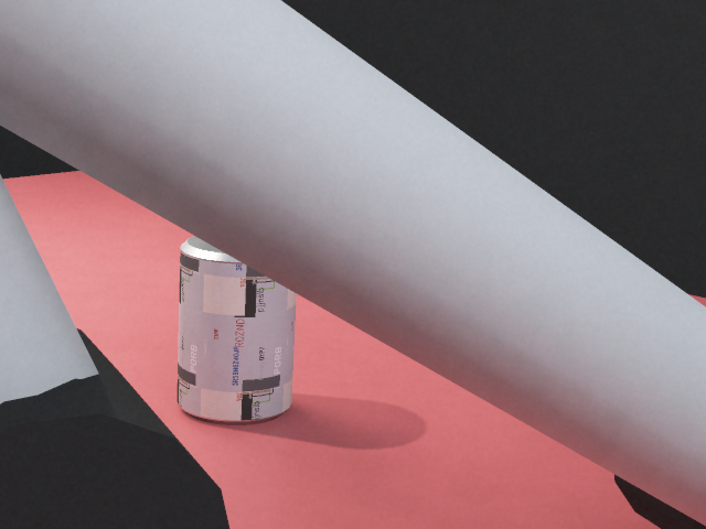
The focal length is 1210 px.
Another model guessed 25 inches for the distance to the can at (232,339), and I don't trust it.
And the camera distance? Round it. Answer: about 29 inches
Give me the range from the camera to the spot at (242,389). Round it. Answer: about 30 inches
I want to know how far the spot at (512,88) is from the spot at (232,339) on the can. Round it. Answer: about 124 inches
